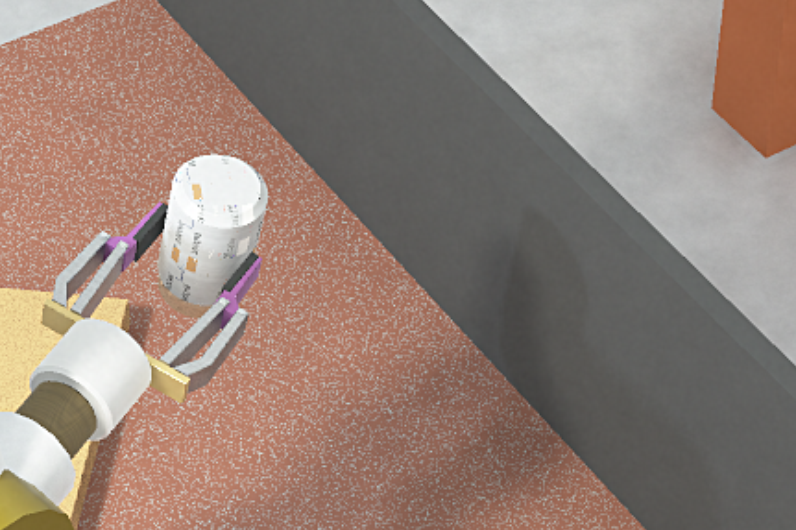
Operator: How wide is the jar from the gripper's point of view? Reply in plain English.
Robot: The span of the jar from edge to edge is 6 centimetres.
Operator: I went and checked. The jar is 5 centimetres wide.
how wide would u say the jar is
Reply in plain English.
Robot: The physical width of the jar comes out to 5 centimetres.
